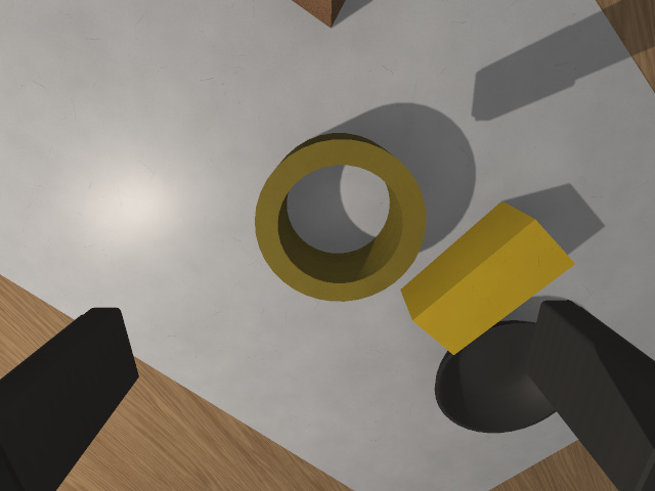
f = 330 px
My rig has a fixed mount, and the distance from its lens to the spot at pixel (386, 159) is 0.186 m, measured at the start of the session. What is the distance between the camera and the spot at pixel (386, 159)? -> 0.186 m from the camera.
